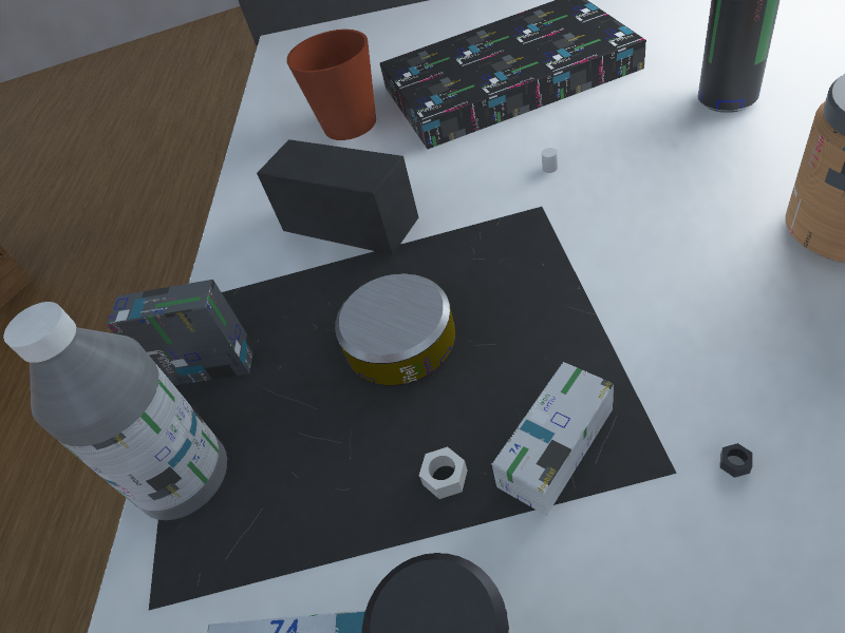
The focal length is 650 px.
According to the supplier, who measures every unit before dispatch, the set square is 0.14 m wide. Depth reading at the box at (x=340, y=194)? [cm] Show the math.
Physical span ≈ 8.2 cm
Opposite edges: (331, 240), (344, 147)
Apparent span = √((344 − 331)² + (240 − 147)²) = 94 px
Distance from the camera = focal length × physical span / apparent span = 650 × 8.2 / 94 = 56.7 cm
